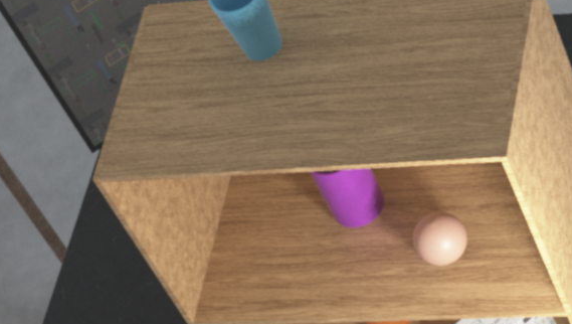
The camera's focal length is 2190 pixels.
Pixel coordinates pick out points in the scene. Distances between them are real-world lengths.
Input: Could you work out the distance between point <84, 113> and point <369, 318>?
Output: 0.73m or so.
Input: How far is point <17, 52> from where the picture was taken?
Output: The camera is 5.12m from point <17, 52>.
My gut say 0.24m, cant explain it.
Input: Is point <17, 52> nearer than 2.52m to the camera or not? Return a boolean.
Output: False
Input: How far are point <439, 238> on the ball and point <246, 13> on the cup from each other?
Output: Roughly 0.38m.
